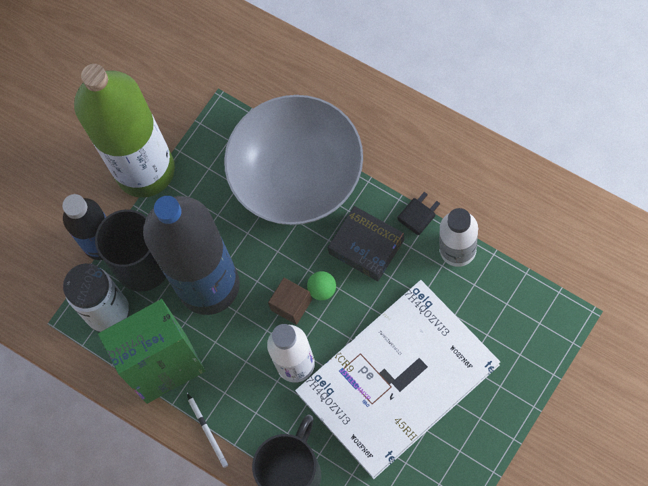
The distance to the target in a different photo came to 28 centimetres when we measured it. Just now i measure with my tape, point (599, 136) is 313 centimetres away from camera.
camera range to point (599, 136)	313 centimetres
